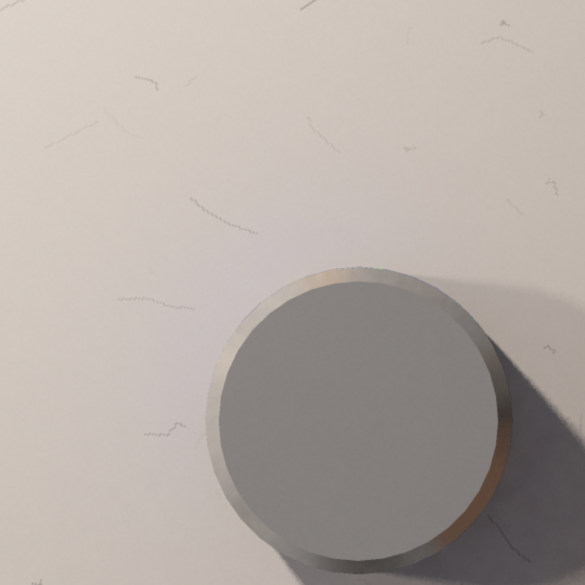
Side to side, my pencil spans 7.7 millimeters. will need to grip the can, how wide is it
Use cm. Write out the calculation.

Distance ≈ 85.0 cm
Opposite edges: (250, 528), (467, 312)
Apparent size = √((467 − 250)² + (528 − 312)²) = 306 px
Focal length ≈ 3070 px
Real size = distance × apparent size ÷ focal length = 85.0 × 306 ÷ 3070 = 8.5 cm
